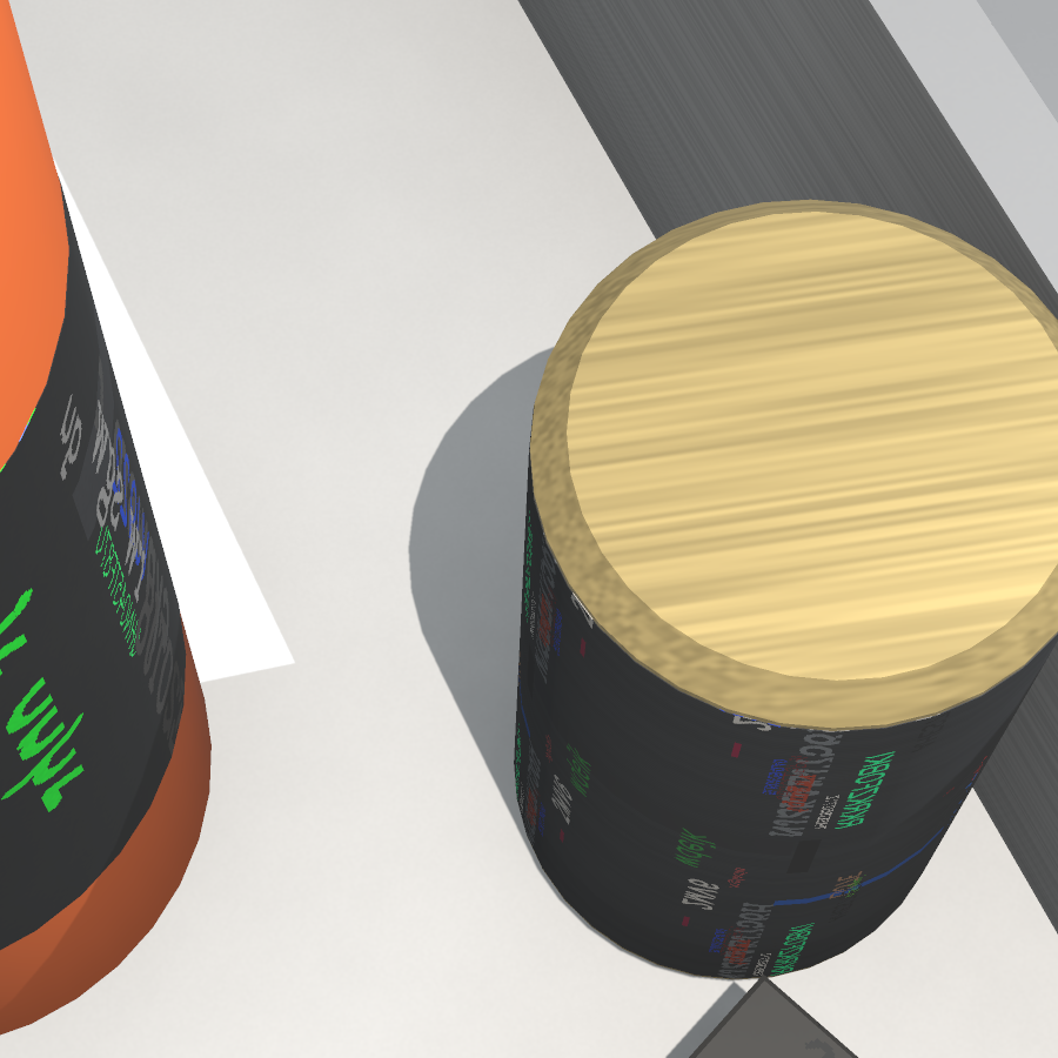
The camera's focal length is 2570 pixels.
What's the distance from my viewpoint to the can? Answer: 0.281 m or so.
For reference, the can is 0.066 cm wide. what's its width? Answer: That 0.066 cm doesn't fit this picture. I'd estimate 0.066 m.
